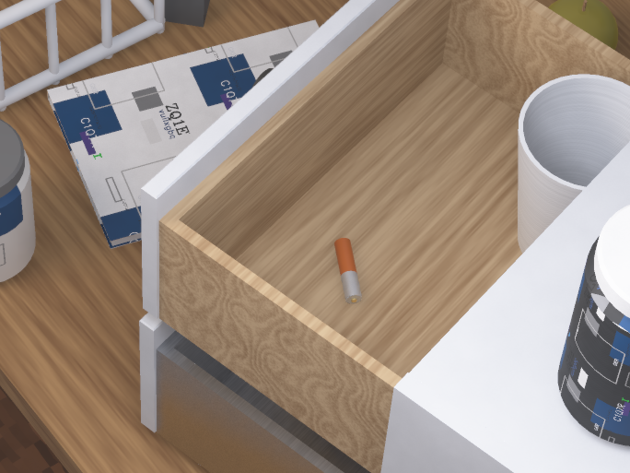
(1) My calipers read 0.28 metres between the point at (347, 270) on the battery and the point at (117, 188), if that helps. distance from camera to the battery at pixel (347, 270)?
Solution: 1.43 metres
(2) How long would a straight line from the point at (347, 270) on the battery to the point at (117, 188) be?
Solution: 0.28 metres
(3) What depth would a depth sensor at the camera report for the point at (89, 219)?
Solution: 1.65 metres
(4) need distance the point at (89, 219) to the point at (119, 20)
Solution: 0.19 metres
